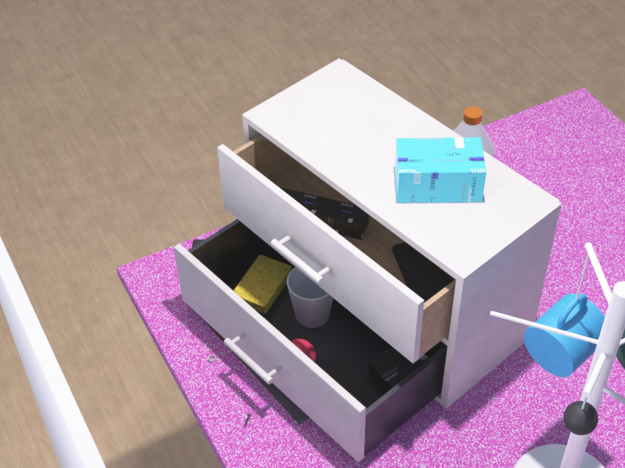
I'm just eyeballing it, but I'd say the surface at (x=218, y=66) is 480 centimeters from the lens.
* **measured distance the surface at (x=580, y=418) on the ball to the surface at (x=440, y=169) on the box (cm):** 43
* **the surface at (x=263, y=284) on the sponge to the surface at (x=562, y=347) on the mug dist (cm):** 59
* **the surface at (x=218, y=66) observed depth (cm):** 381
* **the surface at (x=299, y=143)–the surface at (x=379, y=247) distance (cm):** 22
